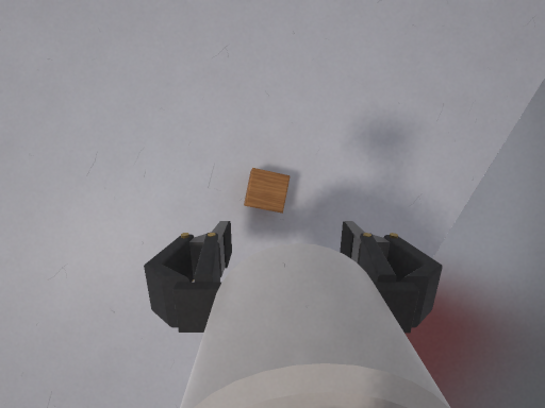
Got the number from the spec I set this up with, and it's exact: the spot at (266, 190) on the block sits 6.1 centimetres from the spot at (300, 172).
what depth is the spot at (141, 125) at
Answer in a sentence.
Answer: In camera coordinates, the spot at (141, 125) has a depth of 26.3 centimetres.
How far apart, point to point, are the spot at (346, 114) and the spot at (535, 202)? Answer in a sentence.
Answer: The segment joining the spot at (346, 114) and the spot at (535, 202) has a length of 199.7 centimetres.
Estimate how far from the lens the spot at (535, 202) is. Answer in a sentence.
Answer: Along the camera's viewing axis, the spot at (535, 202) is 157.9 centimetres out.
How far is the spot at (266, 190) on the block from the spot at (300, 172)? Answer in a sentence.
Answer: Between the spot at (266, 190) on the block and the spot at (300, 172), the distance is 6.1 centimetres.
